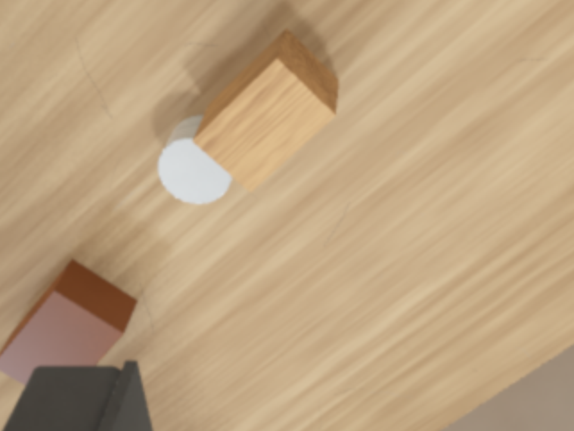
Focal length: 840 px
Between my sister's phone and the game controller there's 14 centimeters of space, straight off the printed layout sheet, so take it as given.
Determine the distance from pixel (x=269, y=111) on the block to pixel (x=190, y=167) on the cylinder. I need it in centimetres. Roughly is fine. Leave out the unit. 5
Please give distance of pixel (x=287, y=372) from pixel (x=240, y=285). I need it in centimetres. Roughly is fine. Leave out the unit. 6
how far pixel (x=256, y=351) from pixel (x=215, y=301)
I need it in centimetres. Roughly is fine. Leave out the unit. 4
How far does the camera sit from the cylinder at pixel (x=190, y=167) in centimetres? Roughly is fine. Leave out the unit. 35
